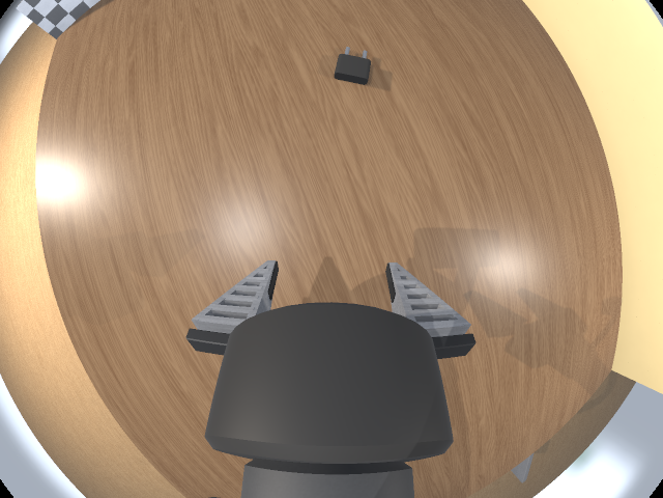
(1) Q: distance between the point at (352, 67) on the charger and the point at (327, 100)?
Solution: About 0.044 m apart.
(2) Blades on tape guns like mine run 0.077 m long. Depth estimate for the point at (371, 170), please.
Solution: That's 0.227 m.
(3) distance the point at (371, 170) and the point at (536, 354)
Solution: ~0.352 m
